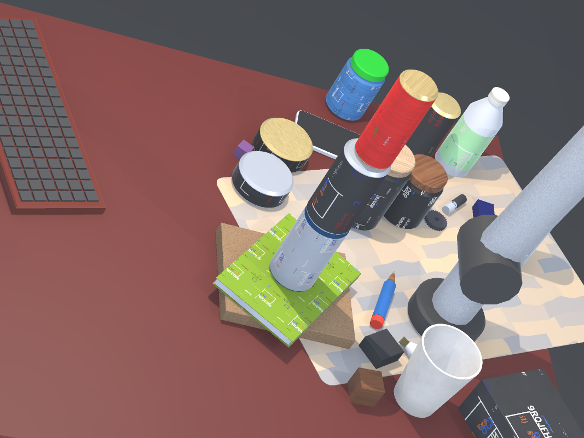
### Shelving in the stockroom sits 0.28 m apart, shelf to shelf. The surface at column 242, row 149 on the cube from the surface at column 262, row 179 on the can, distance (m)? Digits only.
0.07

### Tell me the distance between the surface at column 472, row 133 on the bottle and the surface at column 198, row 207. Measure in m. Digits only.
0.48

